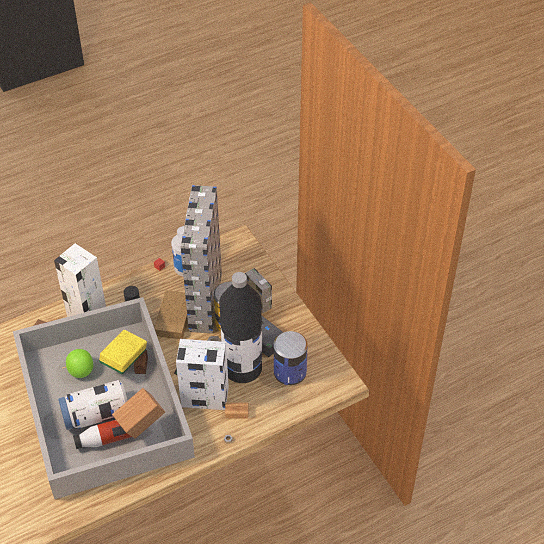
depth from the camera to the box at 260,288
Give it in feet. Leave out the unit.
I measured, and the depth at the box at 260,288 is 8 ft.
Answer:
8
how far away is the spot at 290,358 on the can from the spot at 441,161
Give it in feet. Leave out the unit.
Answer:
1.8
